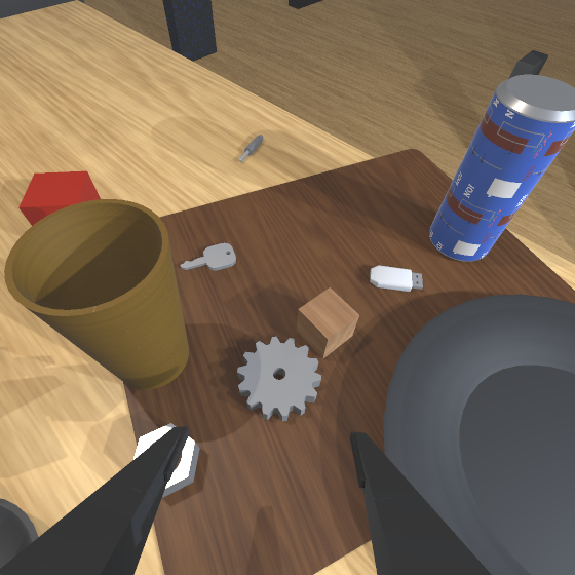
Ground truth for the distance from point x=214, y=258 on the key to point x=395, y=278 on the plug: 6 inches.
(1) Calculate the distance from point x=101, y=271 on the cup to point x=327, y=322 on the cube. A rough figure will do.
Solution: About 6 inches.
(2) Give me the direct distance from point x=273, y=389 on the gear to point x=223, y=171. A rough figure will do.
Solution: About 10 inches.
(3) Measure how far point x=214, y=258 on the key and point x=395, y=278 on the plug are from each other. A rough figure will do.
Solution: 6 inches.
